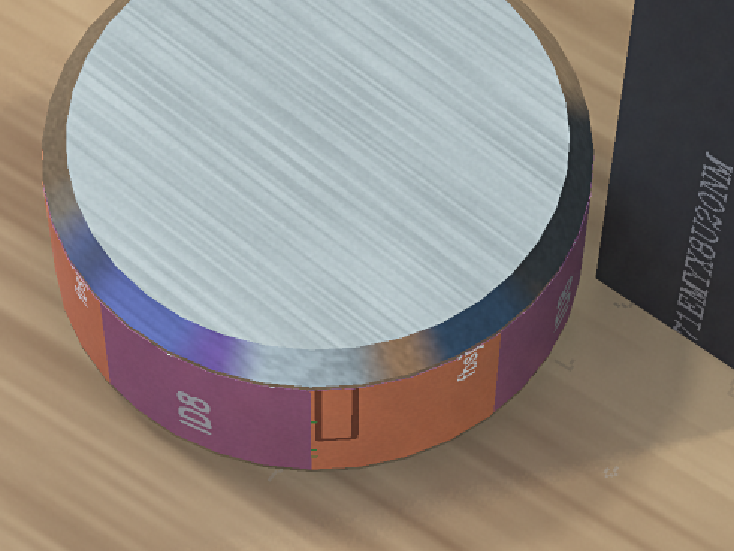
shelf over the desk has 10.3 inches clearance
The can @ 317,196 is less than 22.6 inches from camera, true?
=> Yes.
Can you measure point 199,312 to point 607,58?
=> 4 inches.
